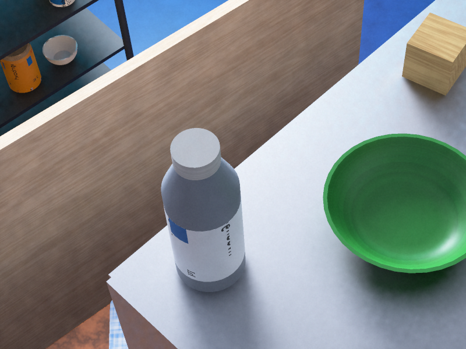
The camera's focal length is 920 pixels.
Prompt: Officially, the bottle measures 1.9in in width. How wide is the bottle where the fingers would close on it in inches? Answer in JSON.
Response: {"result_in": 1.9}

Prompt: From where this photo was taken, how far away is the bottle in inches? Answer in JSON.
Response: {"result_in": 22.2}

